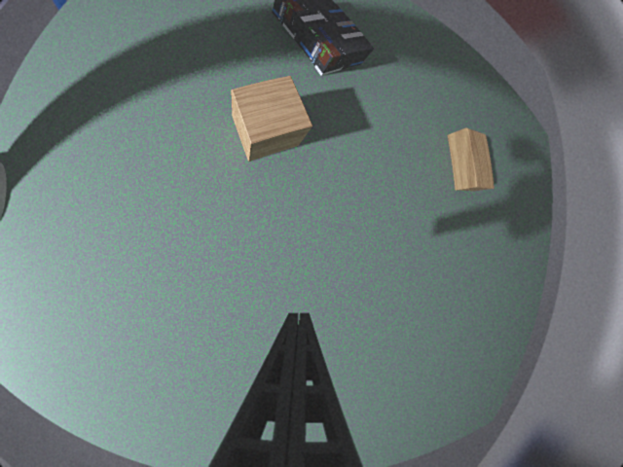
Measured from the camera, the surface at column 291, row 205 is 0.211 metres away.
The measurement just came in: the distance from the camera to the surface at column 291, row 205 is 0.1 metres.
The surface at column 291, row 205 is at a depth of 0.1 metres.
